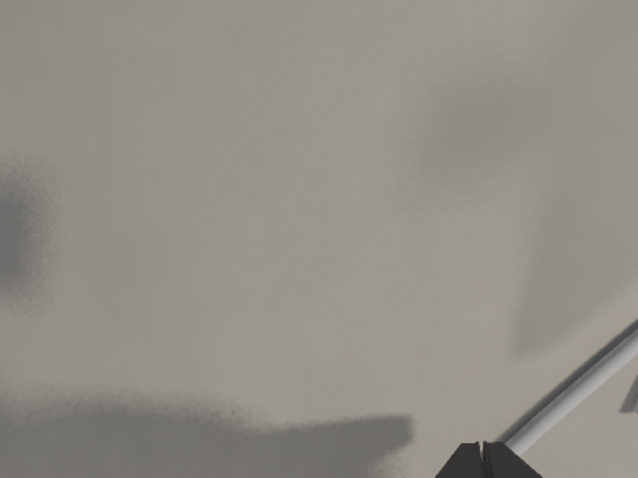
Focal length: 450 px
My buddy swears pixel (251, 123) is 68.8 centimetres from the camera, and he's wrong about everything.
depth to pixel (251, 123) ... 10.5 centimetres.
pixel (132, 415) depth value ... 12.7 centimetres.
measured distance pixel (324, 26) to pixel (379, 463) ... 11.8 centimetres.
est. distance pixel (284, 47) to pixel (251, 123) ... 2 centimetres.
